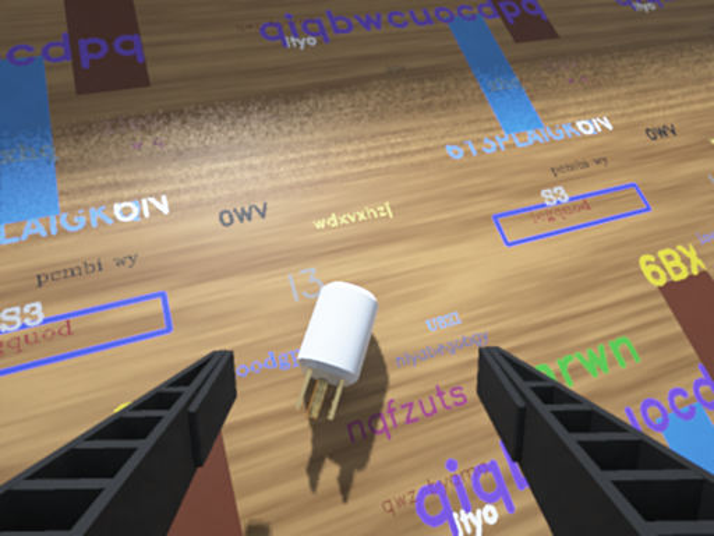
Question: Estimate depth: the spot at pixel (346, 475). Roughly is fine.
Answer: ~18 centimeters

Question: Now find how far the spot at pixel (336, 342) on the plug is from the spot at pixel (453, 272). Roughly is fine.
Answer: ~8 centimeters

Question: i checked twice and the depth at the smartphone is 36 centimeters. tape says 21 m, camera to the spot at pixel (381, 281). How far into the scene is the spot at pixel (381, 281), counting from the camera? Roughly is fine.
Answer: I think there's been a mix-up: it looks like 21 centimeters, not 21 m.

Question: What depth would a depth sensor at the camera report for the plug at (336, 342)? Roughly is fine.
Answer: ~17 centimeters

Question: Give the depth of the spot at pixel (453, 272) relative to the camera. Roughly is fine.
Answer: ~22 centimeters

